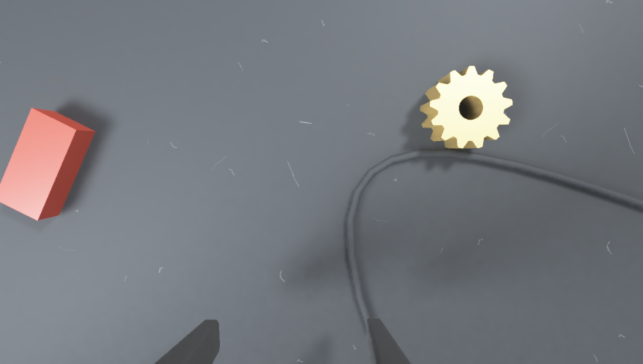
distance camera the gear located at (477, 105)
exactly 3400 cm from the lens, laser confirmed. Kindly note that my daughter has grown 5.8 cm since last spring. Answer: I think there's been a mix-up: it looks like 18.9 cm, not 3400 cm.
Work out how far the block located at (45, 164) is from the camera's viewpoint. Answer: Around 19.8 cm
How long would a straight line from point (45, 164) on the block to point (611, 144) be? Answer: Around 29.7 cm
